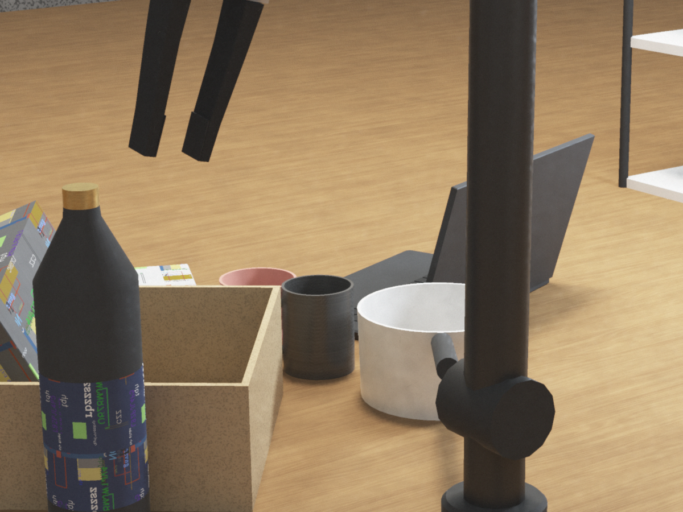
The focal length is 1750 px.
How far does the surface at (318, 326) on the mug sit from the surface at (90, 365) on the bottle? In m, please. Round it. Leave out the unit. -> 0.5
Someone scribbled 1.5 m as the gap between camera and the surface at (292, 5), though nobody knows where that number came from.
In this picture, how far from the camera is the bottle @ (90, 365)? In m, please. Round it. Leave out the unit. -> 1.4
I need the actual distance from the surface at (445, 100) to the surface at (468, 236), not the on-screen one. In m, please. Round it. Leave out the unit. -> 2
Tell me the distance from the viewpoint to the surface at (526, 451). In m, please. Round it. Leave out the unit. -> 1.5
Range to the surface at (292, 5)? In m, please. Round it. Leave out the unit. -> 4.7
